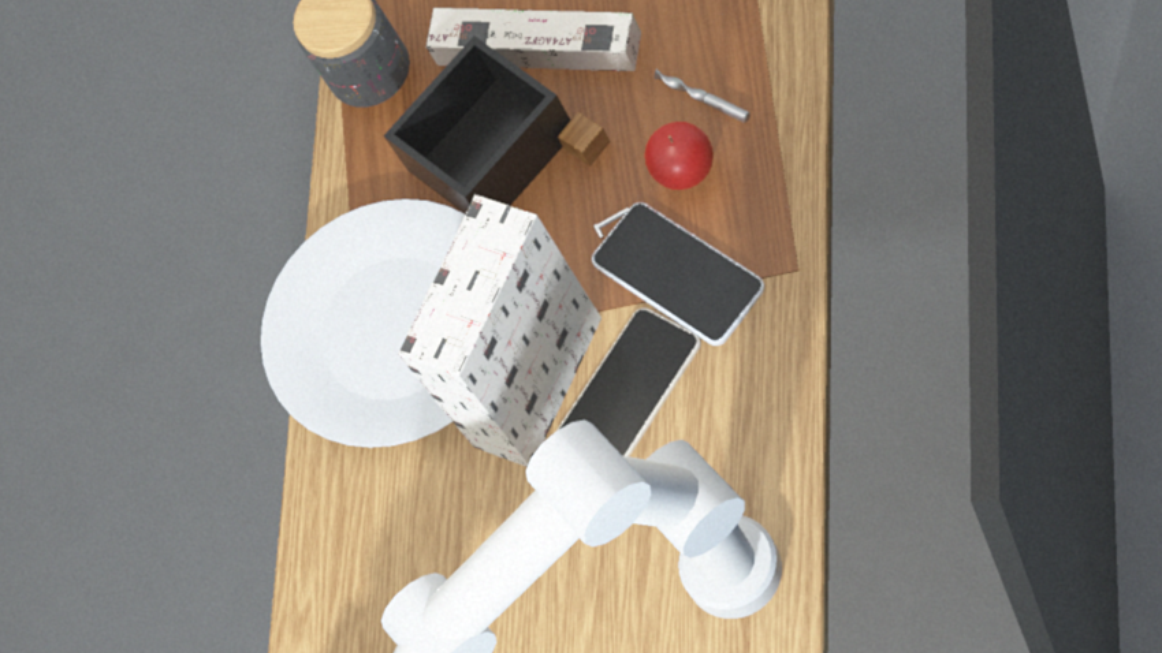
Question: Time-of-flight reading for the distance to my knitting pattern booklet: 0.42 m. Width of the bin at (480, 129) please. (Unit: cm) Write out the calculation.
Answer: Depth: about 267.9 cm
Endpoints: (429, 86), (533, 178)
Size in the image = sqrt((533 - 429)^2 + (178 - 86)^2) = 139 px
Focal length: about 2860 px
Actual size = depth * size in the image / focal length = 267.9 * 139 / 2860 = 13.0 cm
